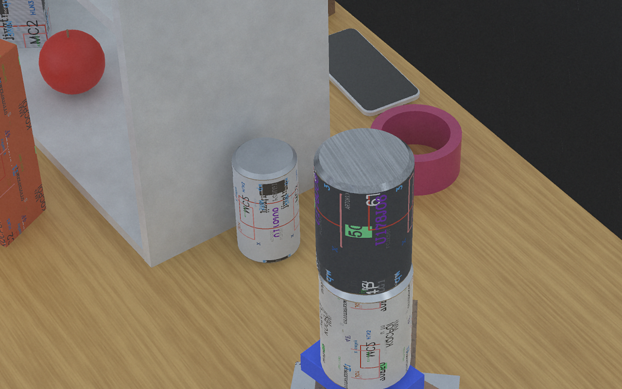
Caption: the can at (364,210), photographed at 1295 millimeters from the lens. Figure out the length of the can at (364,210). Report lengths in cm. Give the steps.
Depth ≈ 129.5 cm (as stated)
Endpoints: (363, 128), (363, 294)
Size in the image = 294 − 128 = 166 px
Focal length ≈ 1530 px
Real size = depth × size in the image / focal length = 129.5 × 166 / 1530 = 14.1 cm
